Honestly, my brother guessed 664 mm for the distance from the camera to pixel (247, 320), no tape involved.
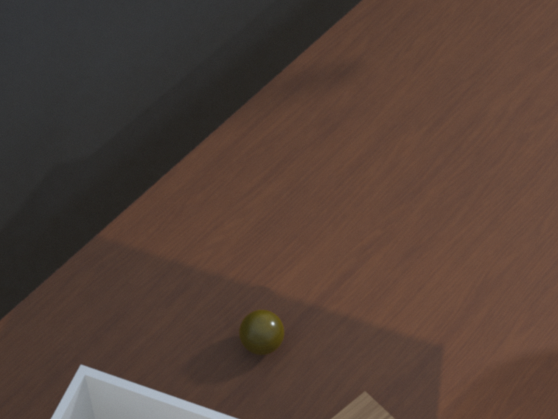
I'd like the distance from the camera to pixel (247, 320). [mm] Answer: 1167
